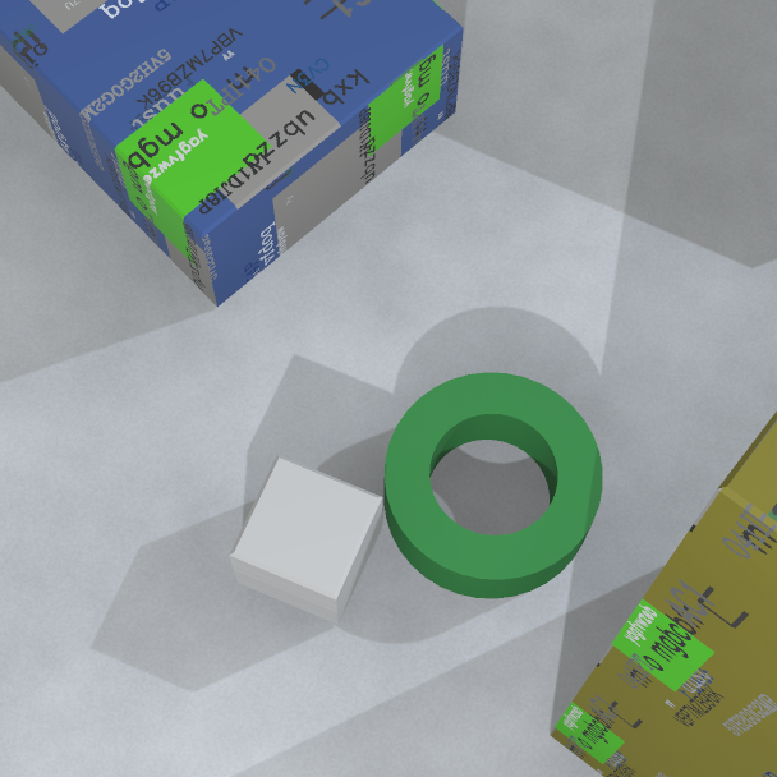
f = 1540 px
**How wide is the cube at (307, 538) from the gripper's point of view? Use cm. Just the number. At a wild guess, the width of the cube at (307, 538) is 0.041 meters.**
3

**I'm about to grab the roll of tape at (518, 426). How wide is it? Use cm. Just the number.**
5.4

